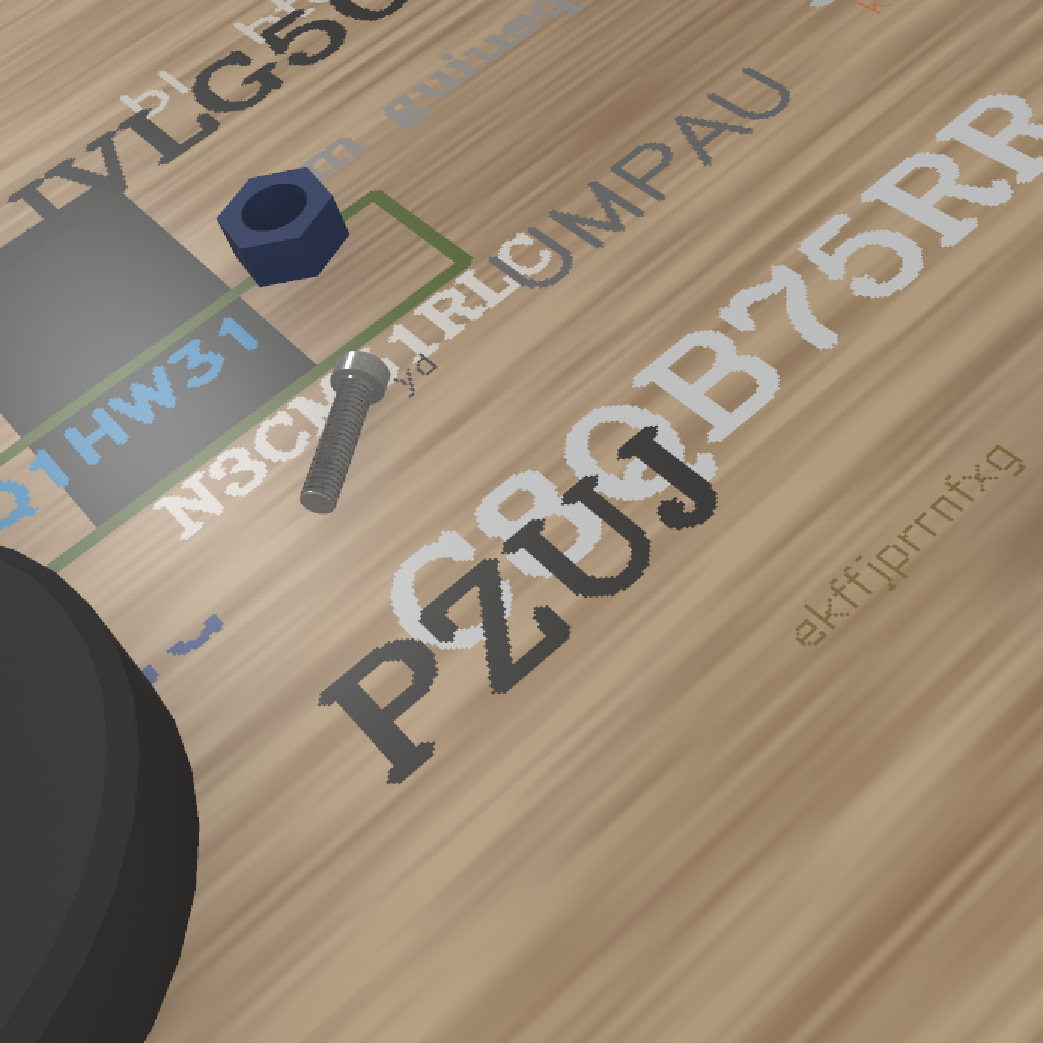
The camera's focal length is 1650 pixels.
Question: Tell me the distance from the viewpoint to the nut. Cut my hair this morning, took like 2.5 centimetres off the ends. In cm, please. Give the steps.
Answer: True span ≈ 2.7 cm
Opposite edges: (233, 252), (334, 201)
Apparent span = √((334 − 233)² + (252 − 201)²) = 113 px
Depth = focal length × true span ÷ apparent span = 1650 × 2.7 ÷ 113 = 39.4 cm
